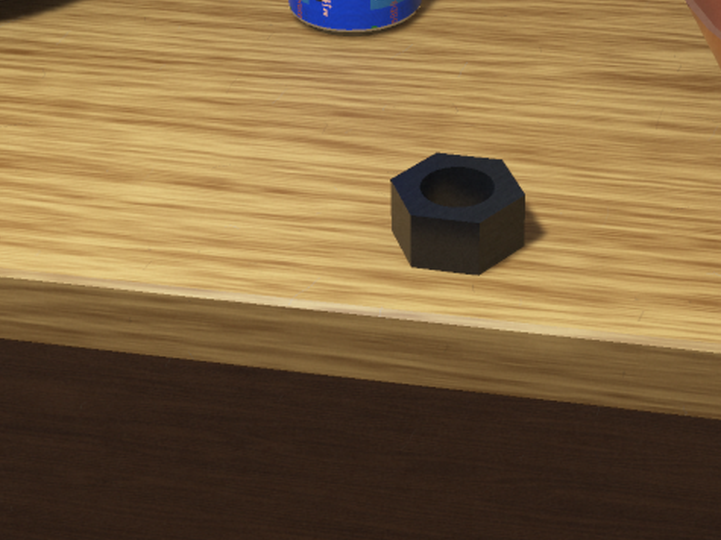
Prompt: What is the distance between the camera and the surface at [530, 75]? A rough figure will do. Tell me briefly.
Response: Approximately 0.7 meters.

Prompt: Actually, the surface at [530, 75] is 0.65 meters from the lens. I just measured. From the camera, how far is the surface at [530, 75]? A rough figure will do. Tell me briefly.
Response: The camera is 0.65 meters from the surface at [530, 75].

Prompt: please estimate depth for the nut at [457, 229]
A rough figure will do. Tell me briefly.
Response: 0.54 meters.

